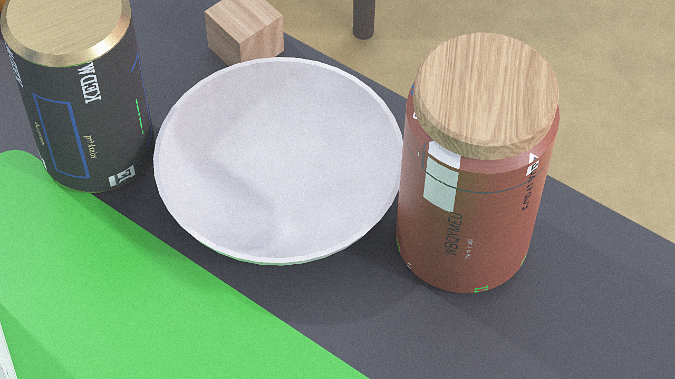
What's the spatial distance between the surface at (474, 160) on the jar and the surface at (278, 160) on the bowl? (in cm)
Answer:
Taking depth into account, the surface at (474, 160) on the jar and the surface at (278, 160) on the bowl are 17.6 centimetres apart.
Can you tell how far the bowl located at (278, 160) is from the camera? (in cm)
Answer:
The distance from the camera to the bowl located at (278, 160) is 76.6 centimetres.
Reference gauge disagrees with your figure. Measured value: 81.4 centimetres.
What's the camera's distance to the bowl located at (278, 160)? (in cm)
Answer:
The distance from the camera to the bowl located at (278, 160) is 81.4 centimetres.
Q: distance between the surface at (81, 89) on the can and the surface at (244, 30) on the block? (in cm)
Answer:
The segment joining the surface at (81, 89) on the can and the surface at (244, 30) on the block has a length of 14.7 centimetres.
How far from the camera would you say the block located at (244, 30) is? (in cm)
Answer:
Relative to the camera, the block located at (244, 30) sits at a depth of 83.1 centimetres.
